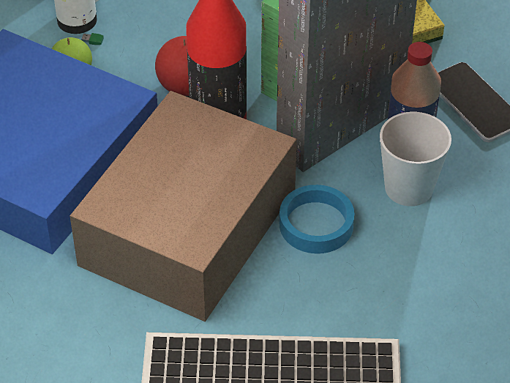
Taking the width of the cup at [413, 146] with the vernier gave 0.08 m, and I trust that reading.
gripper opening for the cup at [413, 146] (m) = 0.08
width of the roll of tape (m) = 0.1
